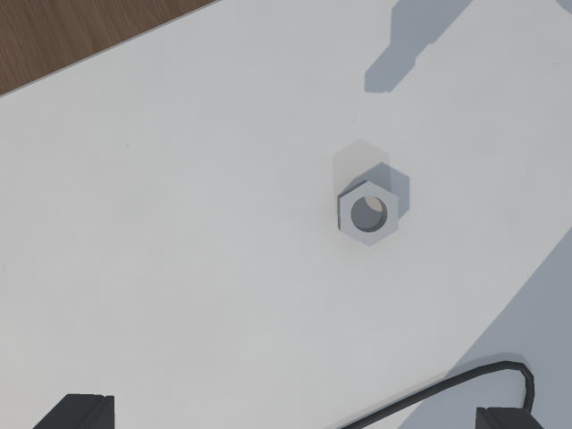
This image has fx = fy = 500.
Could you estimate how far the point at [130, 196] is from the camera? 29.8 cm
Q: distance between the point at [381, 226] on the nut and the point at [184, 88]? 13.7 cm
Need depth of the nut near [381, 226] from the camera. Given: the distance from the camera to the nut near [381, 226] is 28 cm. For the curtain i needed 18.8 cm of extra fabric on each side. 28 cm
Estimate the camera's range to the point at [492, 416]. 12.2 cm
